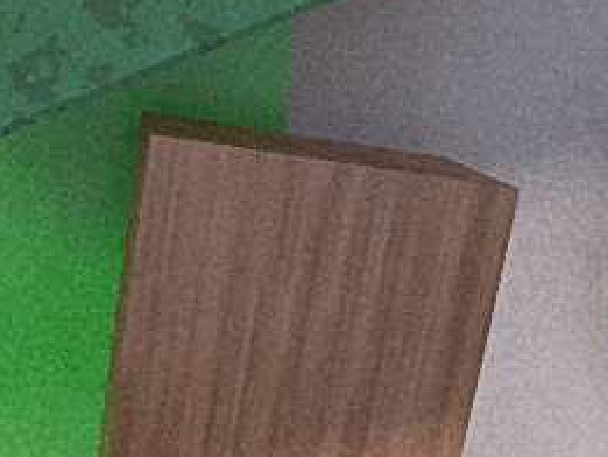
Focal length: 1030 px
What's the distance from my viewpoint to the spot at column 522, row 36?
14.3 cm.

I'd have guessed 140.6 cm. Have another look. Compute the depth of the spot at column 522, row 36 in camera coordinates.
14.3 cm.

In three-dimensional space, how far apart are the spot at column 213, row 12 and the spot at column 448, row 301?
4.2 cm.

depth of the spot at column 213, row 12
11 cm.

